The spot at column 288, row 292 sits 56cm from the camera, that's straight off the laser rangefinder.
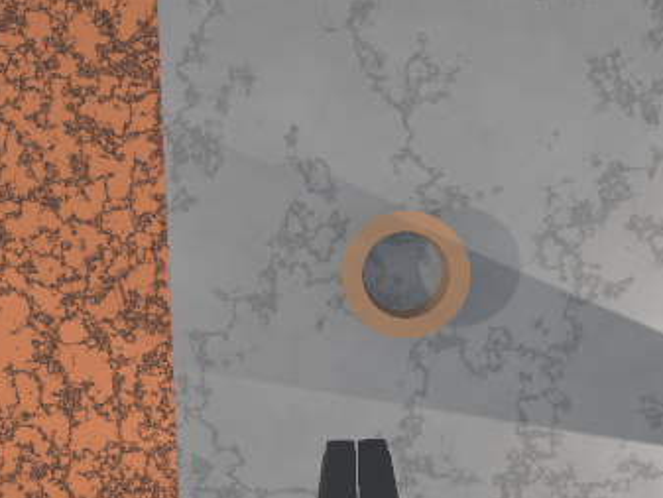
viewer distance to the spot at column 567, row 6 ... 52.2cm.
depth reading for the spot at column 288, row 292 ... 56cm.
